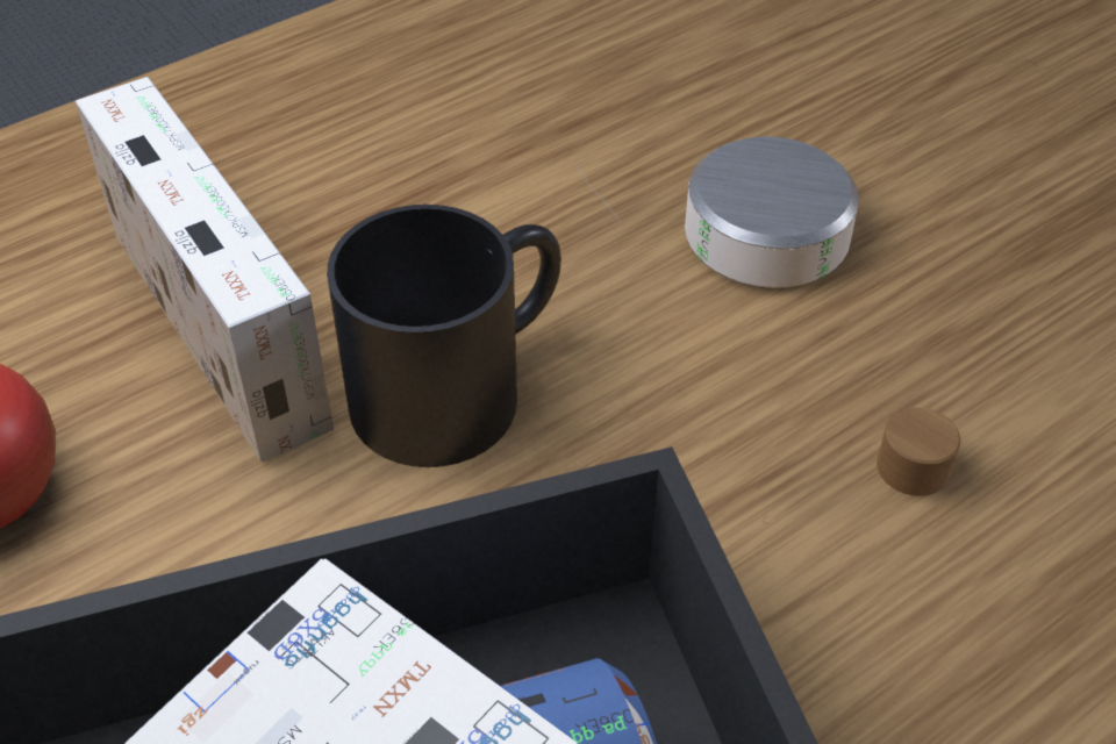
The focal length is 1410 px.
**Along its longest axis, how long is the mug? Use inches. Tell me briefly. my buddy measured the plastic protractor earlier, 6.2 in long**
4.5 in, roughly.

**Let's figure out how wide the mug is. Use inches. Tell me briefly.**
Around 3.1 in across.

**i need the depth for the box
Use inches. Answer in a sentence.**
The box sits about 23 in away.

